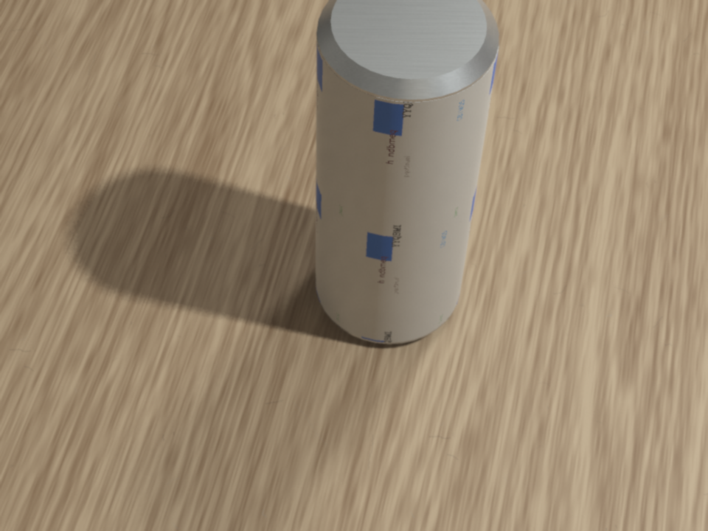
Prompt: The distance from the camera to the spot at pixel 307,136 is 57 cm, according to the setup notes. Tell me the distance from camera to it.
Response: 57 cm

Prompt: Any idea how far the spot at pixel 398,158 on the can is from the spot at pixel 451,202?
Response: About 3.5 cm

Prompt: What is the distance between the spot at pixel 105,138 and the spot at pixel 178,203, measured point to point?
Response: About 4.9 cm

